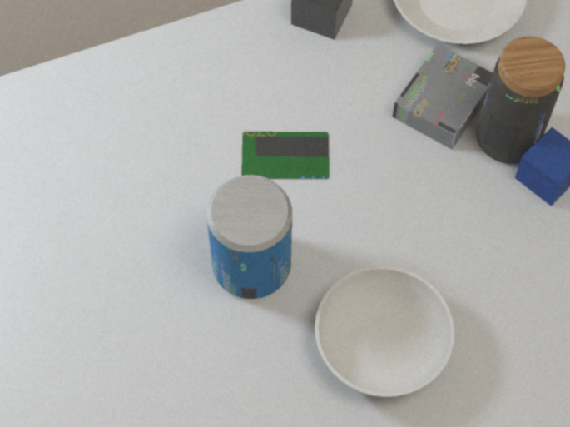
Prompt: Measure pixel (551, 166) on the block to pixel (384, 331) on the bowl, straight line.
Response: about 22.2 centimeters

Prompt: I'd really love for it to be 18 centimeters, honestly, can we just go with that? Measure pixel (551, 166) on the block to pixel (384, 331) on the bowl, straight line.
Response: about 22.2 centimeters

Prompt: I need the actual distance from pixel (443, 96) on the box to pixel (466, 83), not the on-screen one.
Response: about 2.8 centimeters

